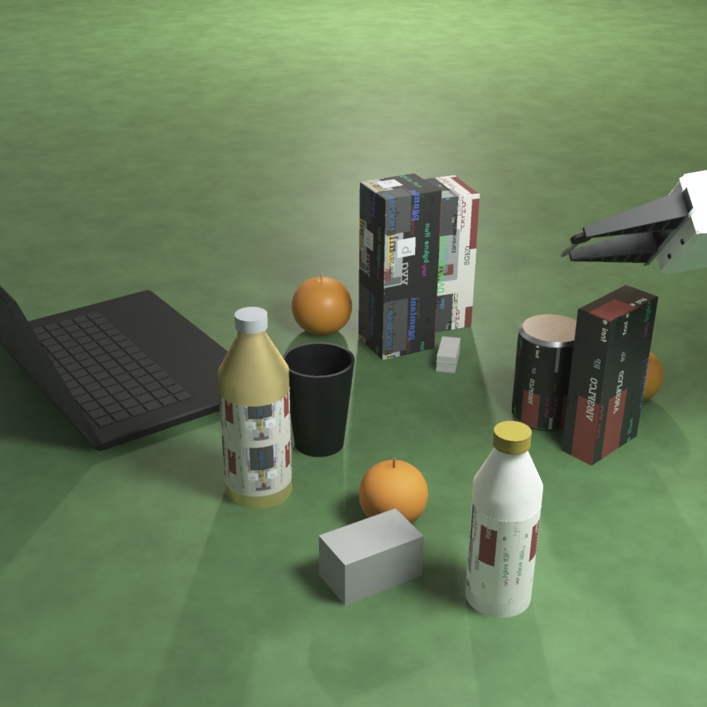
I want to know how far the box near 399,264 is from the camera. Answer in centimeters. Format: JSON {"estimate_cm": 126.3}
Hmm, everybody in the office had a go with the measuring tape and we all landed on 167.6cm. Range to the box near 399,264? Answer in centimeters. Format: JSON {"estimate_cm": 167.6}
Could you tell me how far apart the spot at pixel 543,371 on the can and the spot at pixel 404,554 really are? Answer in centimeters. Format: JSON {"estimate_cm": 39.6}
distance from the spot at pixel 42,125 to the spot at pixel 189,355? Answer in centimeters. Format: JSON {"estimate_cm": 143.6}
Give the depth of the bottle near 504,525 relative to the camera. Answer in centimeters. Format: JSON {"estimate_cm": 115.4}
